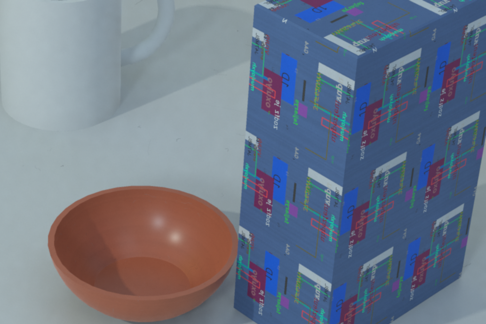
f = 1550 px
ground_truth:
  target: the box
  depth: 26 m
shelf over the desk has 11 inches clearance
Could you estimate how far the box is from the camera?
That 26 m doesn't fit this picture. I'd estimate 26.1 inches.

